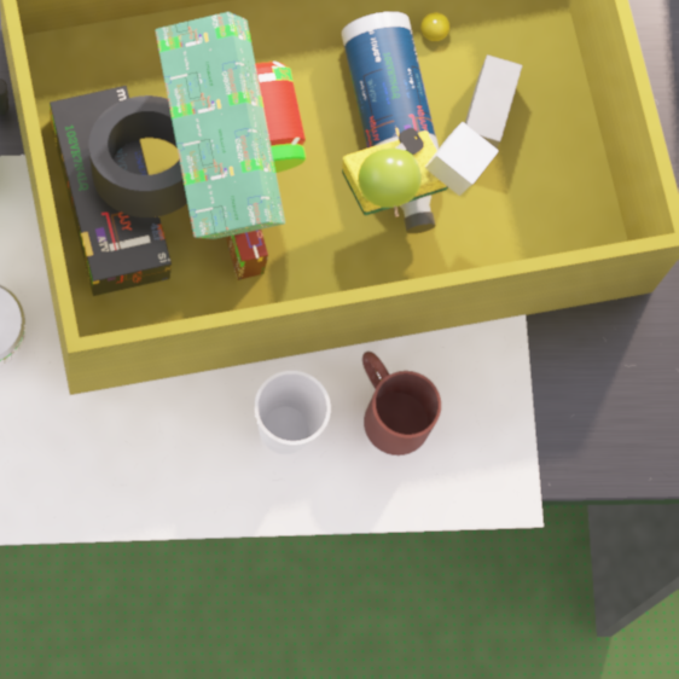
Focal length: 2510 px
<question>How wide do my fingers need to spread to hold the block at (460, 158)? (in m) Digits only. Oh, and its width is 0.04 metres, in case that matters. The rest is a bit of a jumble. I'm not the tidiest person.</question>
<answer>0.04</answer>
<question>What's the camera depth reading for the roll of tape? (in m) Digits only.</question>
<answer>2.2</answer>
